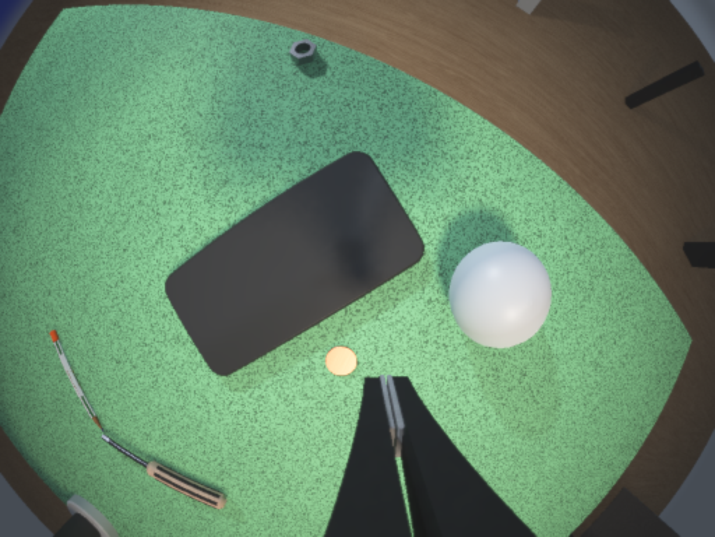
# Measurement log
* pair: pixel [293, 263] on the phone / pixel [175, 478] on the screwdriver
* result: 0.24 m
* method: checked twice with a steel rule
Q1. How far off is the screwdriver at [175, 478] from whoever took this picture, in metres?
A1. 0.184

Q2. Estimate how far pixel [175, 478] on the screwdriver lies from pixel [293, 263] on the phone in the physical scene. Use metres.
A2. 0.24

